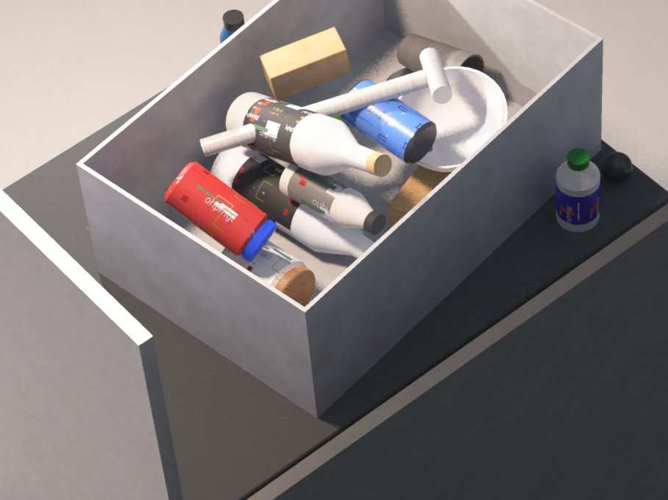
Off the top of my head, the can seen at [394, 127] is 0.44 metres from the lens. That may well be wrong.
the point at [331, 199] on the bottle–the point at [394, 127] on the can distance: 0.13 metres
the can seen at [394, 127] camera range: 3.54 metres
